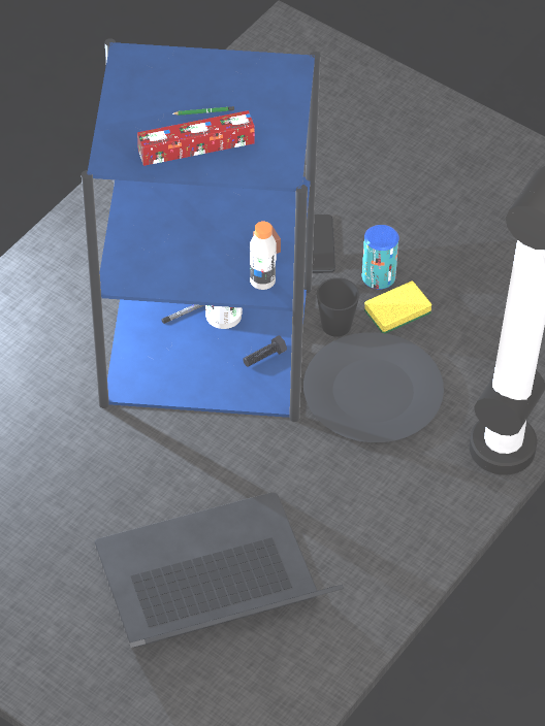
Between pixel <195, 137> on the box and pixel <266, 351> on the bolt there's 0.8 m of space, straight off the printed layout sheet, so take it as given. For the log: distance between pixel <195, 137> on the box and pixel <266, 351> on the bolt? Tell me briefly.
Straight line: 0.8 m.

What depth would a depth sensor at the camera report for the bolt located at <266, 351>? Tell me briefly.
The depth is 5.4 m.

